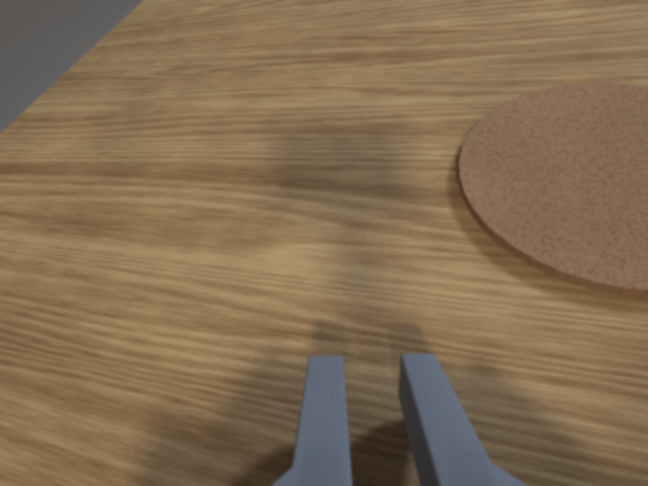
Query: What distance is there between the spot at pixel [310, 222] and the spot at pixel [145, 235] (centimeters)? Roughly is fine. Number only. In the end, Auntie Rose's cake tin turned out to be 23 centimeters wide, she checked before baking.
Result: 7
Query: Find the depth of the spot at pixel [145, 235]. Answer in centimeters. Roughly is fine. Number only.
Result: 16
